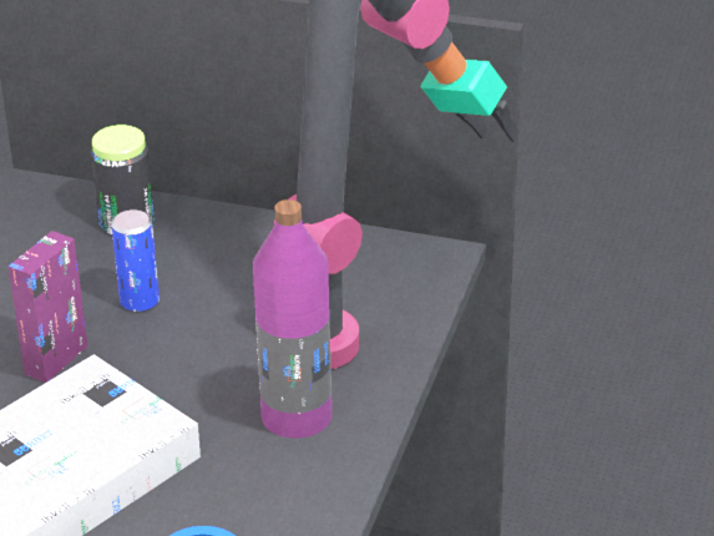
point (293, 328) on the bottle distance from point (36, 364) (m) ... 0.38
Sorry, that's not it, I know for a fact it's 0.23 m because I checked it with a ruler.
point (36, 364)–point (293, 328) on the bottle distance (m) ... 0.23
